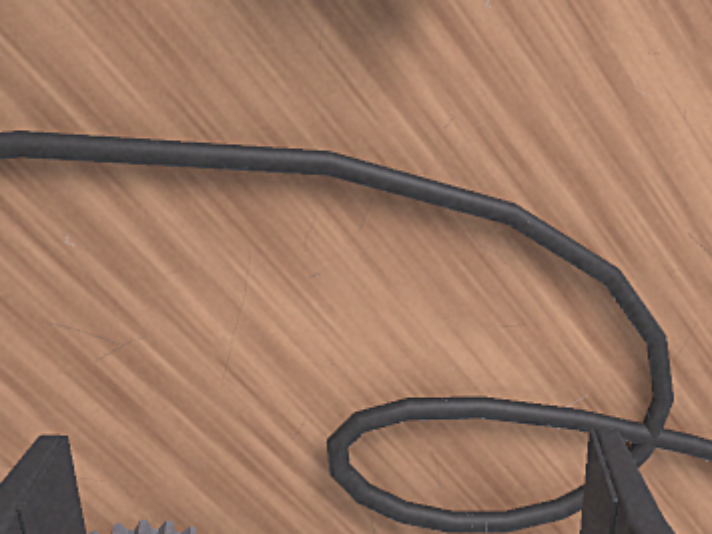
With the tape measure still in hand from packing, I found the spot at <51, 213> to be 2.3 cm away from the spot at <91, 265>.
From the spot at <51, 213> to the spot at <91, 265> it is 2.3 cm.
